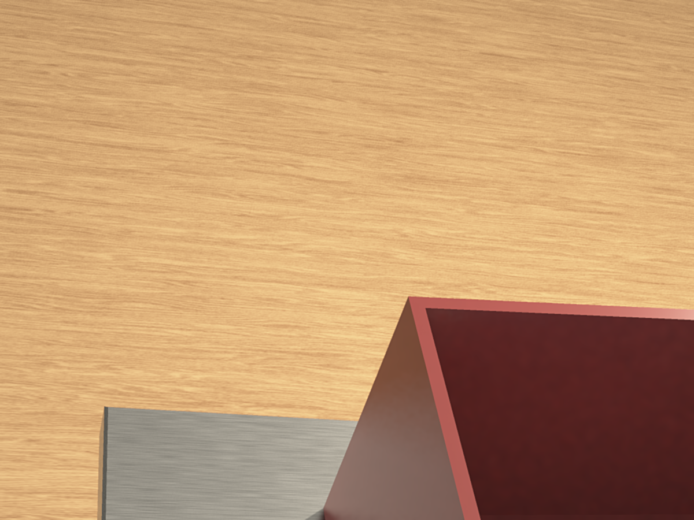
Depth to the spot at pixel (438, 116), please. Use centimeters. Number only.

252.3

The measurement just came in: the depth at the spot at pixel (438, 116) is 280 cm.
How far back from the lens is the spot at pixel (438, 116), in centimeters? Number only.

280

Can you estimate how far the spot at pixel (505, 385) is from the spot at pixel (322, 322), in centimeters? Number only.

160.6

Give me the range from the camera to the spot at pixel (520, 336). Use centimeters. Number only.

66

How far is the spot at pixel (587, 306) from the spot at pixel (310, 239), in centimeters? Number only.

178.3

